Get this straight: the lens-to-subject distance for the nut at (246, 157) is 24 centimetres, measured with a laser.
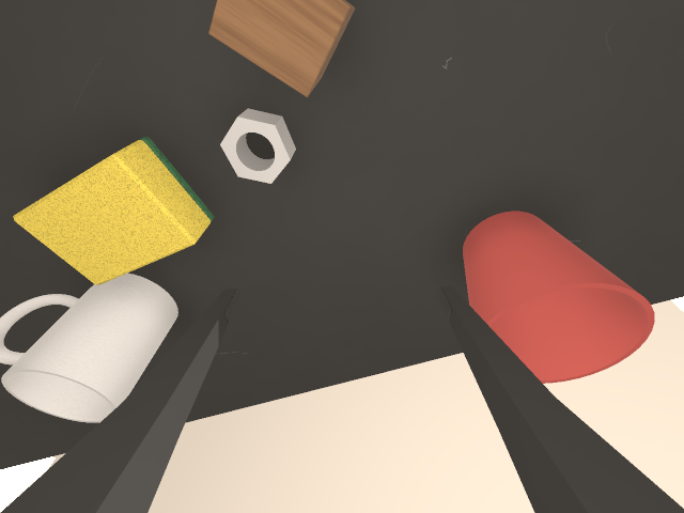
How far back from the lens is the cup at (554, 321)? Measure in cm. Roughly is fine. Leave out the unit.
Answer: 26
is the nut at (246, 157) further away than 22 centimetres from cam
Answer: Yes
